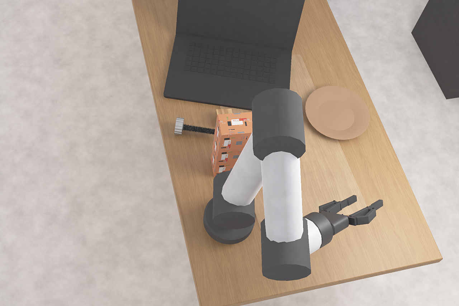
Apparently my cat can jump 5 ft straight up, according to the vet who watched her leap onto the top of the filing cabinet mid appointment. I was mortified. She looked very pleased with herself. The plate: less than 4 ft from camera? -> no
